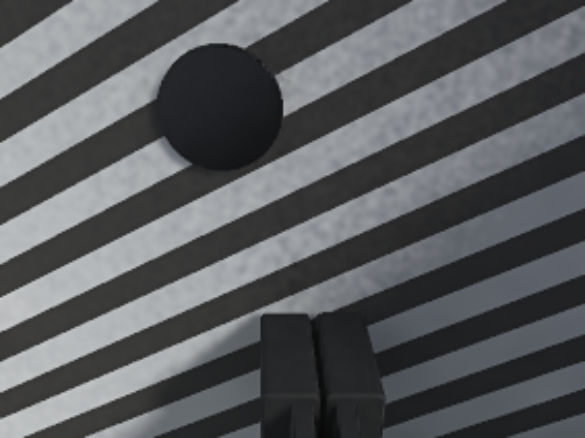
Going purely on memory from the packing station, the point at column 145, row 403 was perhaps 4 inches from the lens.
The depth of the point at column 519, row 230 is 4.6 inches.
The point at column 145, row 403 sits 5.3 inches from the camera.
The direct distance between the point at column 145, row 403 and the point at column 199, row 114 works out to 2.5 inches.
